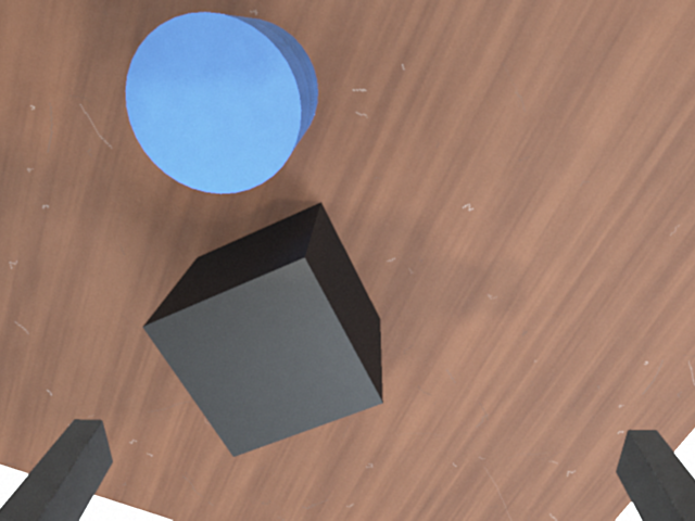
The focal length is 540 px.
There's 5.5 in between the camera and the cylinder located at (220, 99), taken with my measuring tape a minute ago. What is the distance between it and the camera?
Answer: 5.5 in
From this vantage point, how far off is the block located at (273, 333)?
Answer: 6.3 in
